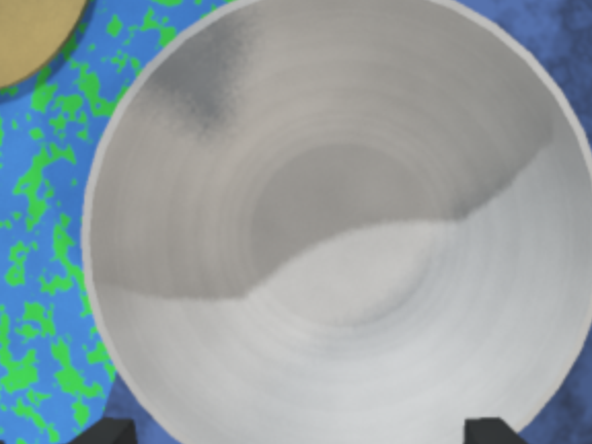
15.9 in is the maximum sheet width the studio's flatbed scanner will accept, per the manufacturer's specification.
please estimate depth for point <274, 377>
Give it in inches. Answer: I'd say 8.1 in.
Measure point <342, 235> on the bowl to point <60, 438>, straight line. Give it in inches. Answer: Somewhere around 6.1 in.
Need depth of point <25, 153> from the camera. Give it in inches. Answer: Maybe 8.8 in.
